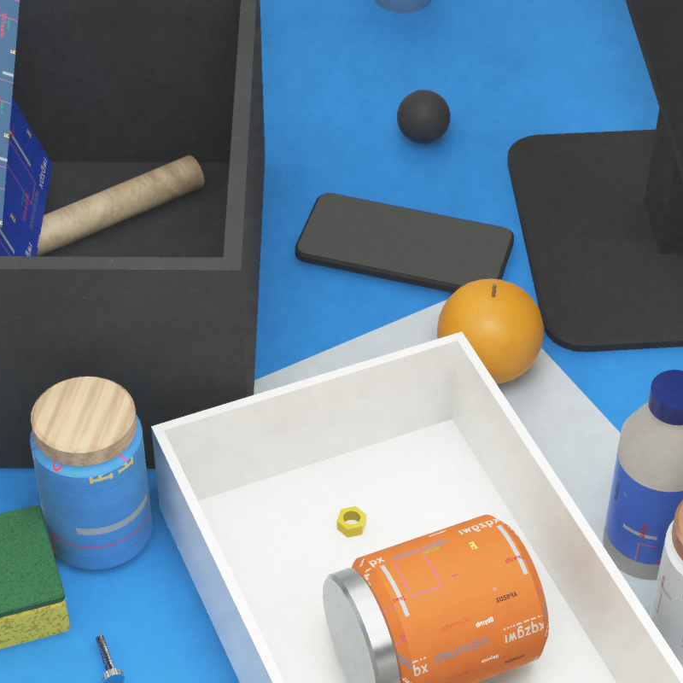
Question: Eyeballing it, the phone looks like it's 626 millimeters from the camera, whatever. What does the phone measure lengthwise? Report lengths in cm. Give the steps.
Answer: Distance from the camera ~ 128.8 cm
Opposite edges: (305, 225), (505, 265)
Size in the image = sqrt((505 - 305)**2 + (265 - 225)**2) = 204 px
Focal length ~ 1850 px
Real size = distance from the camera * size in the image / focal length = 128.8 * 204 / 1850 = 14.2 cm
